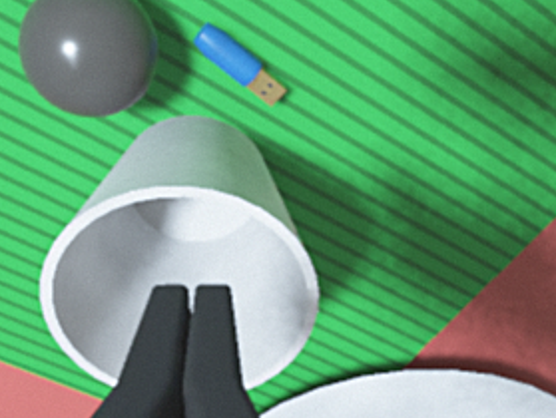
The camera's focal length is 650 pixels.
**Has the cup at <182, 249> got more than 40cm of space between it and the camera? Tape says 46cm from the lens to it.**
yes

